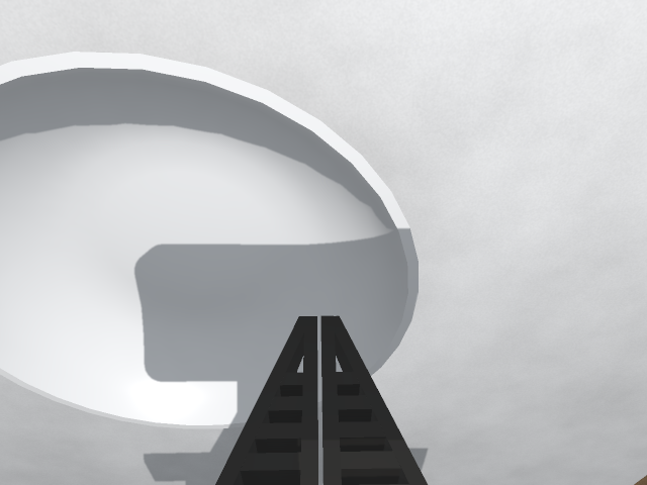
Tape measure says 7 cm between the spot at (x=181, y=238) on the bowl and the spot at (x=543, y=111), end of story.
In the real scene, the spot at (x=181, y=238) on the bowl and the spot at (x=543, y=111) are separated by 7 cm, point to point.
